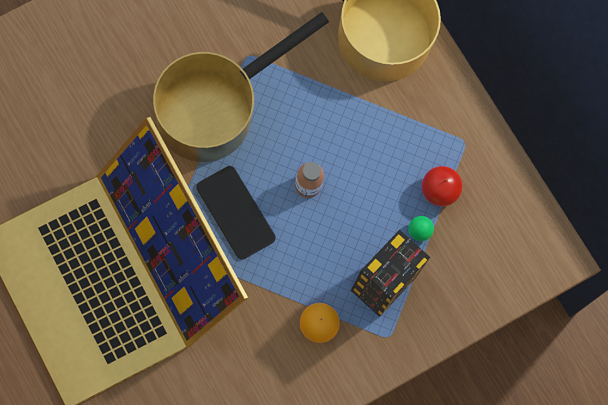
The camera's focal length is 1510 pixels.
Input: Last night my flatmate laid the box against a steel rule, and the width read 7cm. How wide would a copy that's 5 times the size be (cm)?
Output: 35cm
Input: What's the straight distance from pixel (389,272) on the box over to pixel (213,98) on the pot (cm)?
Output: 46cm
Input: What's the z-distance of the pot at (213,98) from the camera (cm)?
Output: 258cm
